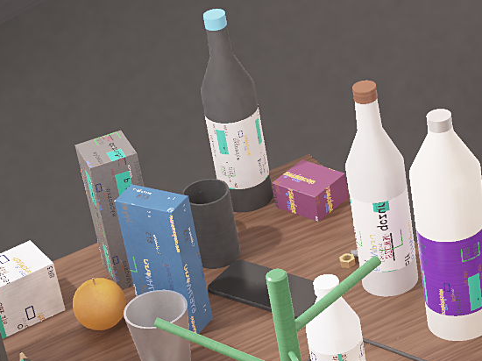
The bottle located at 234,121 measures 7 cm across.
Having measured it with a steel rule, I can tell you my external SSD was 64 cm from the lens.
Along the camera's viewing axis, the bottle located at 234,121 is 281 cm out.
